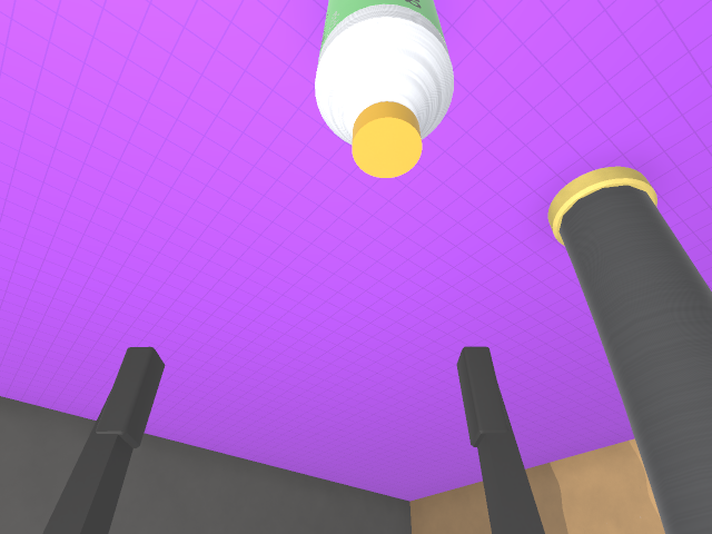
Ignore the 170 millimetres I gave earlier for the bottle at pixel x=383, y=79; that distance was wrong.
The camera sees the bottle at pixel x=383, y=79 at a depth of 191 millimetres.
